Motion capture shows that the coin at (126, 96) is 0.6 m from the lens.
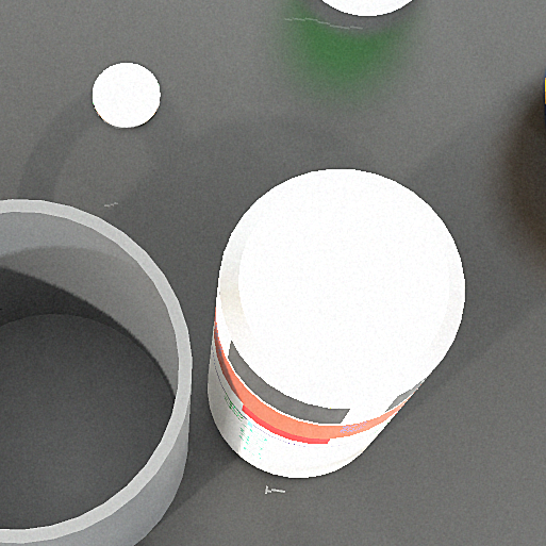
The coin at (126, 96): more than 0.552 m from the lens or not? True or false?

True

